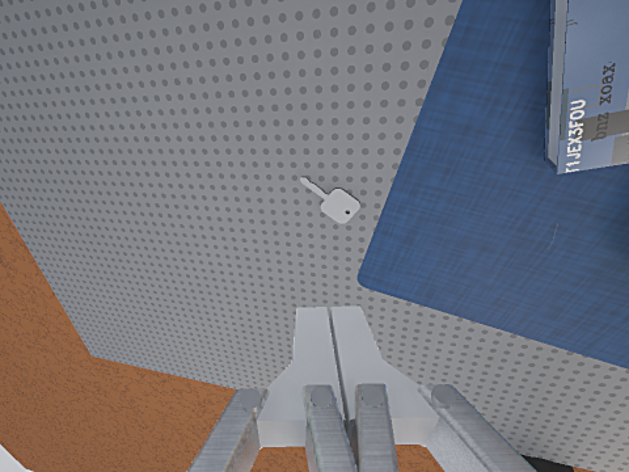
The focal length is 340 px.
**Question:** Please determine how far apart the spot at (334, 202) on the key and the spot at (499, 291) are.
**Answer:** Around 16.3 centimeters, point to point.

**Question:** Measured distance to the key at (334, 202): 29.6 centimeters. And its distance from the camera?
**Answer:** The camera is 29.6 centimeters from the key at (334, 202).

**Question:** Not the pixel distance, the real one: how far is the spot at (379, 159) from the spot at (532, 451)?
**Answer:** It comes to 40 centimeters.

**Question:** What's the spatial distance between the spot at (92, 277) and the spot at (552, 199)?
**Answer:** It comes to 50.9 centimeters.

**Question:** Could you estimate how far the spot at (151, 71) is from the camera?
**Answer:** Depth: 26.6 centimeters.

